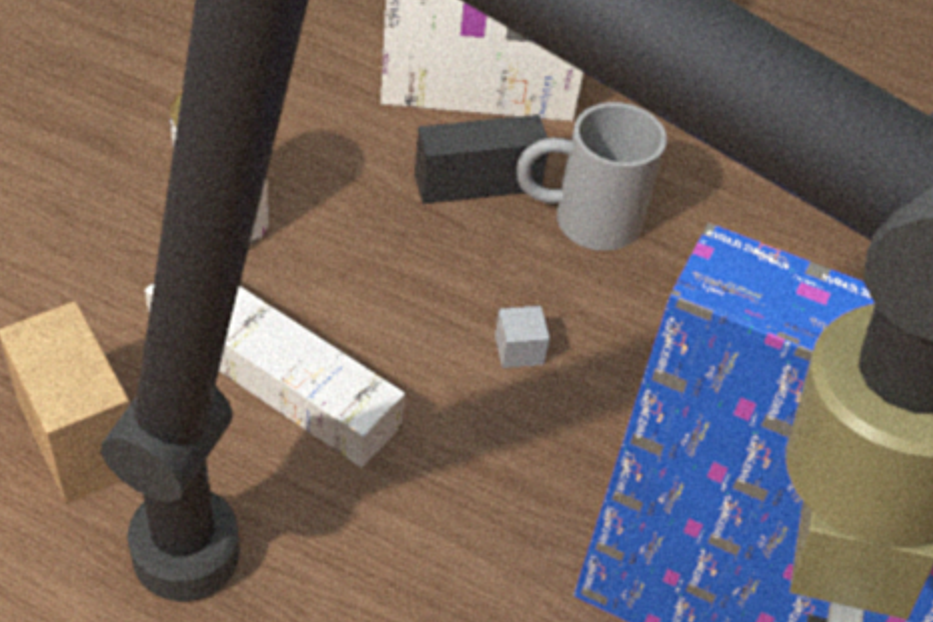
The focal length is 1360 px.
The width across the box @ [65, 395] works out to 2.4 in.
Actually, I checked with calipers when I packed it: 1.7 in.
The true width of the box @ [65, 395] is 1.7 in.
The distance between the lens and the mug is 28 in.
